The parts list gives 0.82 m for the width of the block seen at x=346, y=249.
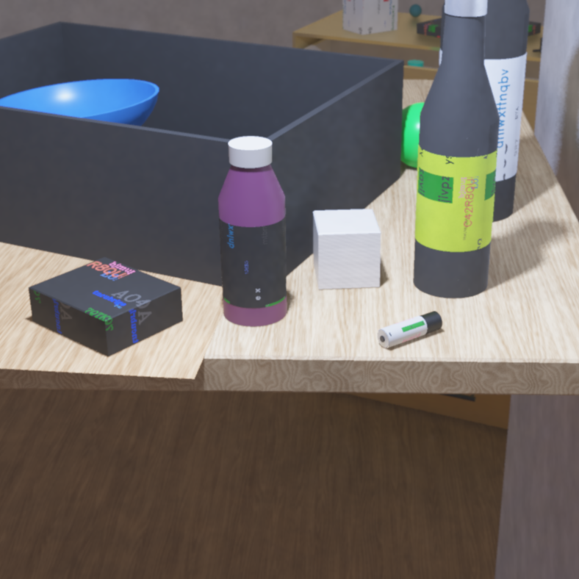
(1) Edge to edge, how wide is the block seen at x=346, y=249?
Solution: Roughly 0.052 m. The 0.82 m figure must have the wrong number or unit.
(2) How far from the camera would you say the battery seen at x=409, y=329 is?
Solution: ~0.758 m
